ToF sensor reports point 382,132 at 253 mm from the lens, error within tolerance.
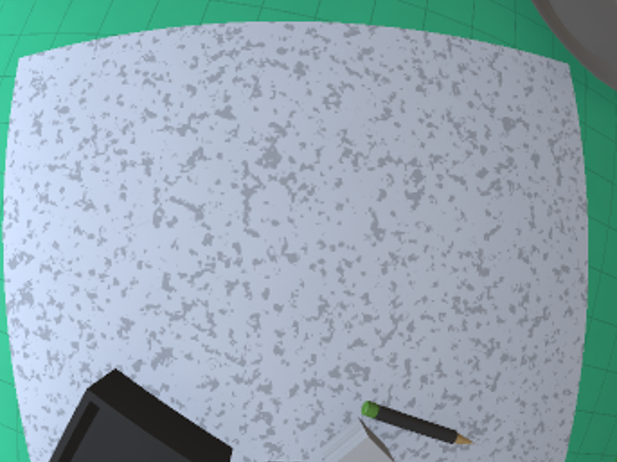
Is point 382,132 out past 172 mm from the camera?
Yes.

